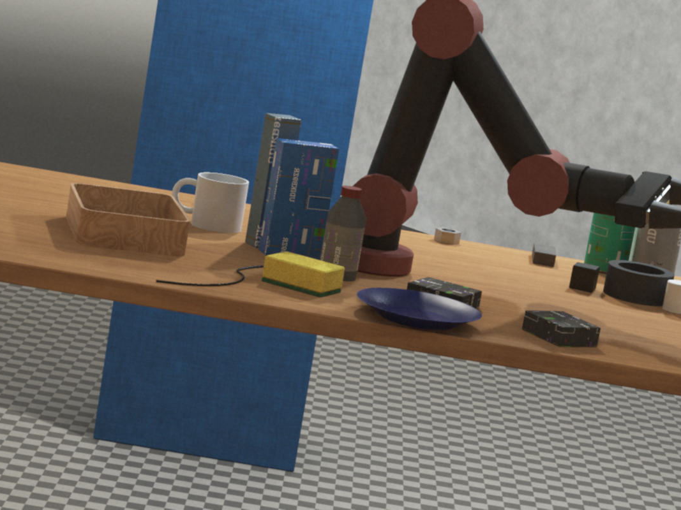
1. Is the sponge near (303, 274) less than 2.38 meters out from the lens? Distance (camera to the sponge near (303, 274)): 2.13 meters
yes
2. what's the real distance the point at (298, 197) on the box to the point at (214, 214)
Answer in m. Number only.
0.14
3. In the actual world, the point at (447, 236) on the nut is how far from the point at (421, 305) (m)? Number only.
0.43
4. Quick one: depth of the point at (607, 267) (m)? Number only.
2.53
